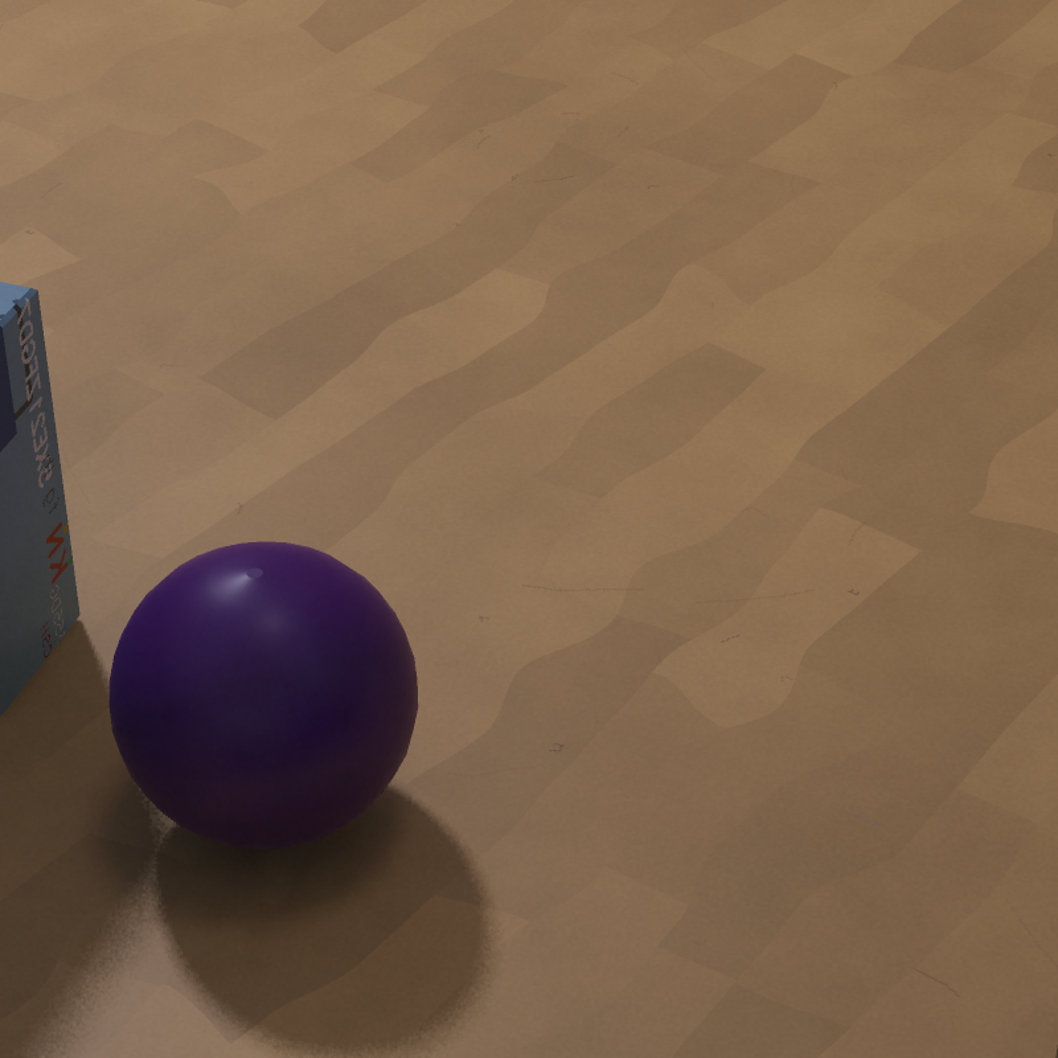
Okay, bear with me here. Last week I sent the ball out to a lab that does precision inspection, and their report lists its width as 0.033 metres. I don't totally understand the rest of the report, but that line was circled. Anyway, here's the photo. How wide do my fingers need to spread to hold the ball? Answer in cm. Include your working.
Actual span ≈ 3.3 cm, as given
Answer: 3.3 cm
